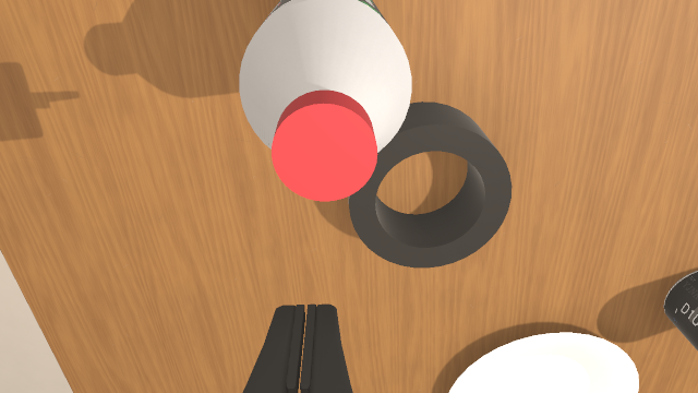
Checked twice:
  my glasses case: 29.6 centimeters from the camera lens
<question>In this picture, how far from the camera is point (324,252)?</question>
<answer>Looks like 40.7 centimeters.</answer>
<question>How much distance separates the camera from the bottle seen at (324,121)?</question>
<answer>Maybe 13.1 centimeters.</answer>
